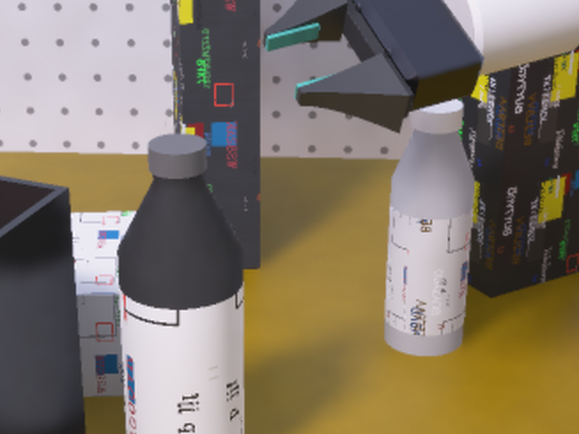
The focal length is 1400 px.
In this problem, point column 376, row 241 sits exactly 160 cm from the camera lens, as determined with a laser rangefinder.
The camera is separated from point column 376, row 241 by 160 cm.
